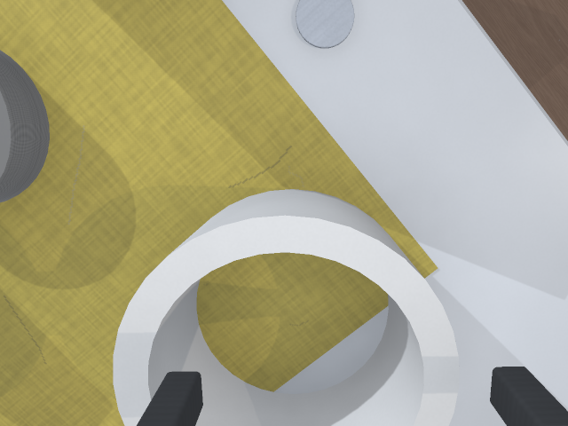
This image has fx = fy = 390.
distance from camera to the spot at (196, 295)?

It's about 15.6 cm away.

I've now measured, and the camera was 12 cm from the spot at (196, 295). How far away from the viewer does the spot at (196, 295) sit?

It's 12 cm away.

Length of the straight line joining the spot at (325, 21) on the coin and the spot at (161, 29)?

Straight line: 4.3 cm.

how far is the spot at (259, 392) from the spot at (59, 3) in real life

It comes to 12.4 cm.

